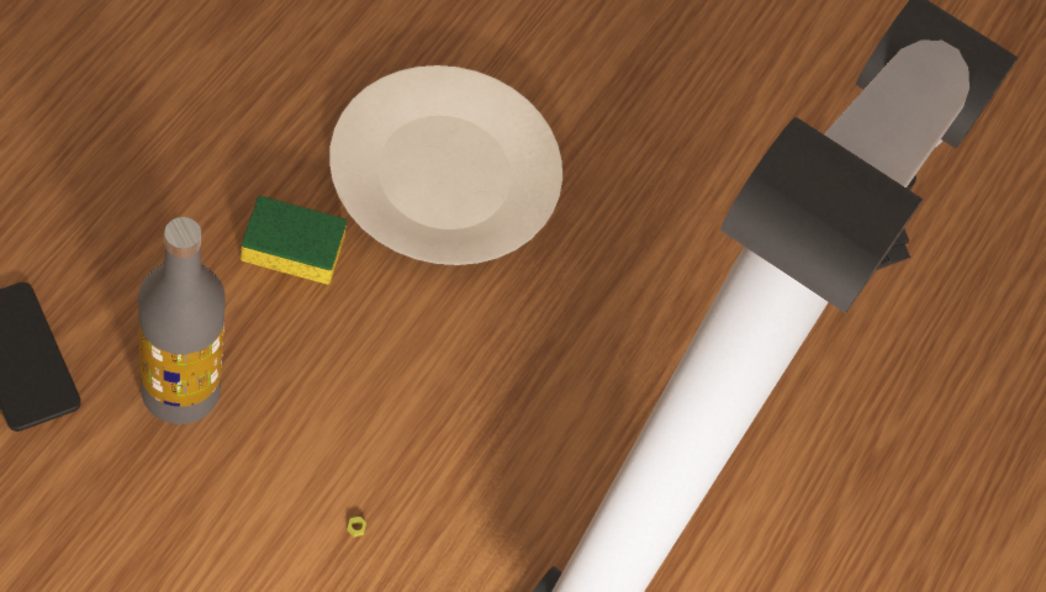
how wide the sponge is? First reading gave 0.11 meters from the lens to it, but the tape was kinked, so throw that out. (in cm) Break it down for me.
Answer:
Depth: about 196.7 cm
Edges: (284, 272), (301, 208)
Size in pixels = sqrt((301 - 284)^2 + (272 - 208)^2) = 66 px
Focal length: about 1960 px
True size = depth * size in pixels / focal length = 196.7 * 66 / 1960 = 6.6 cm
